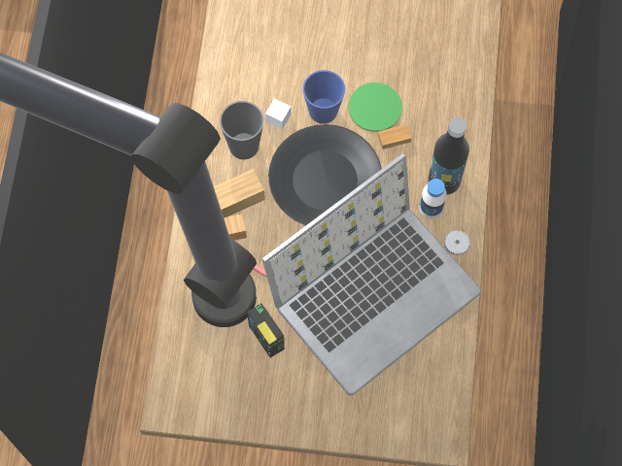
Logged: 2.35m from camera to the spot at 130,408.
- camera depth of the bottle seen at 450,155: 1.75m
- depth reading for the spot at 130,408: 2.35m
